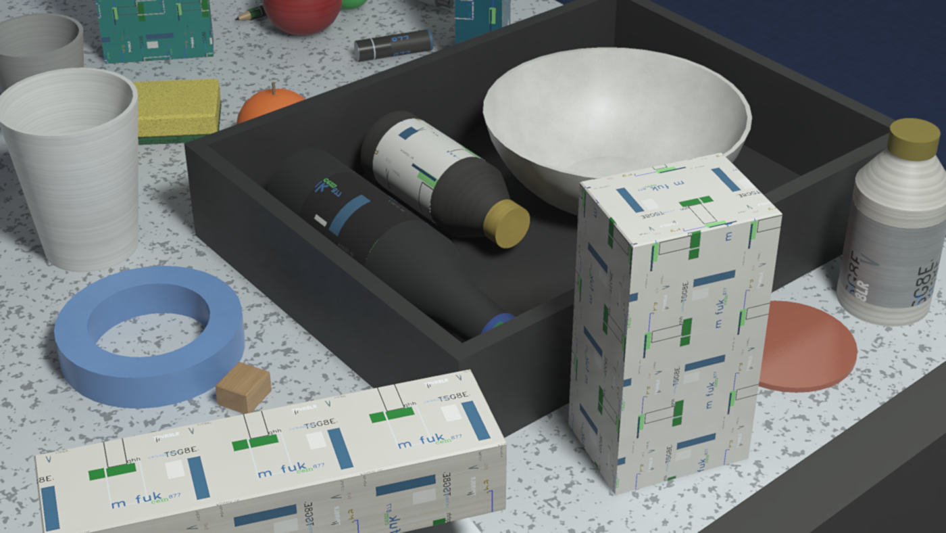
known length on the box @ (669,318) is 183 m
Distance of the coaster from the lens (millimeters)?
969 millimeters.

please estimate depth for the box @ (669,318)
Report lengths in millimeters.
805 millimeters.

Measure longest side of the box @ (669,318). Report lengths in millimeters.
About 183 millimeters, going by the photo. Is 183 m a typo?

